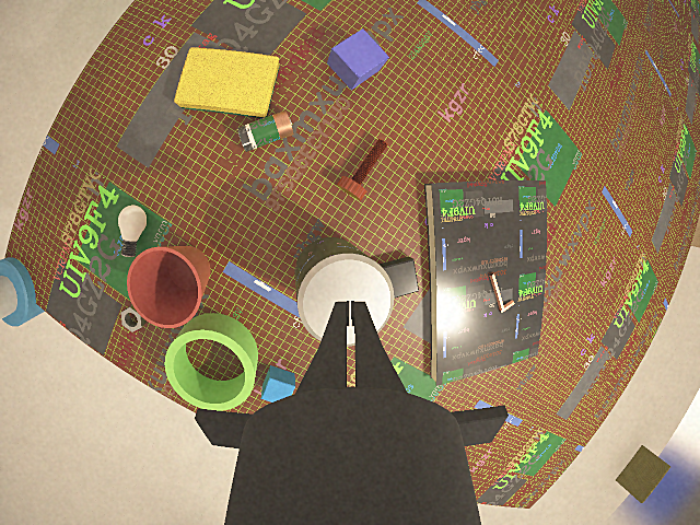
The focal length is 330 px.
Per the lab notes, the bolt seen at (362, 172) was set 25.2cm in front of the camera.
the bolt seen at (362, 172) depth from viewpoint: 25.2cm
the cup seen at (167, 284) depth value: 24.2cm
